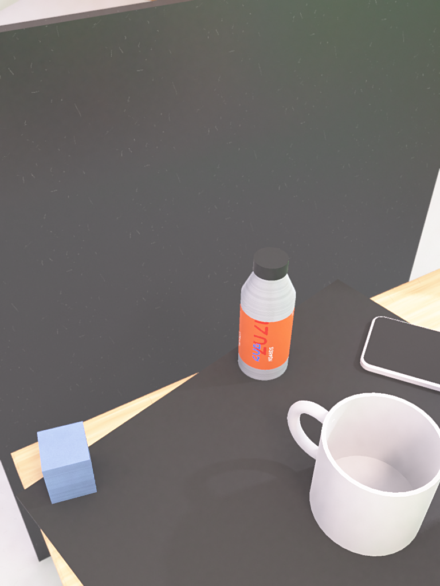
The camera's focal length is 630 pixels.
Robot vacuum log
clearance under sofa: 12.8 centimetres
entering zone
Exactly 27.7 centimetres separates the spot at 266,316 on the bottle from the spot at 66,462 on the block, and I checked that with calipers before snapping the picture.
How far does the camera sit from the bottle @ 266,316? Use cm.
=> 74.1
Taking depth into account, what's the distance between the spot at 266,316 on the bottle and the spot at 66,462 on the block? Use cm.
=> 27.7
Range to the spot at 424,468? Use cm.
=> 65.7
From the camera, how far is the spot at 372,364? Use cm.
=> 82.4
